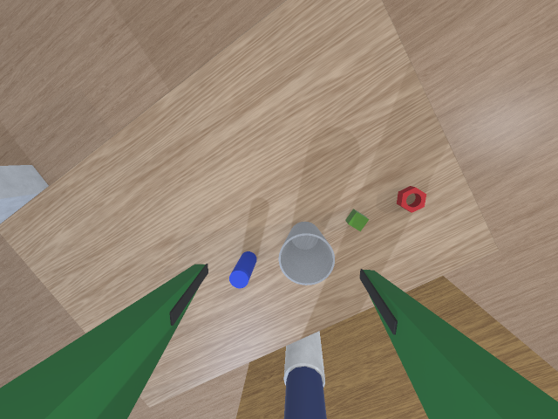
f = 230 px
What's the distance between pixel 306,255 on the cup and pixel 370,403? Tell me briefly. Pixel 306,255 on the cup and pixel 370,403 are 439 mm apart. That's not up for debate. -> 439 mm, going by the figure you gave.
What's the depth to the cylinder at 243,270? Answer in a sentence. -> The depth is 332 mm.
